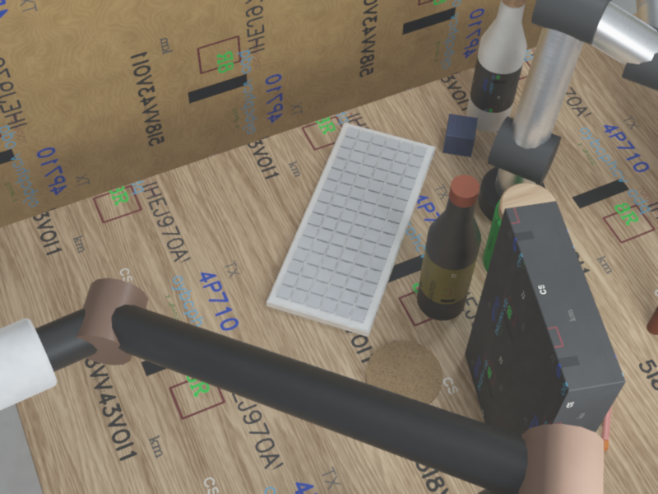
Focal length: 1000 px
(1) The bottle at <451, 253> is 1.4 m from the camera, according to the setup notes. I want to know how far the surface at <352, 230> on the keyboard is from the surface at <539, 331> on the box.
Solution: 0.532 m.
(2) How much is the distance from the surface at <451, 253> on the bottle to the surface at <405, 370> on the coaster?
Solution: 0.208 m.
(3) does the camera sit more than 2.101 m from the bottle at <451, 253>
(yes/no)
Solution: No.
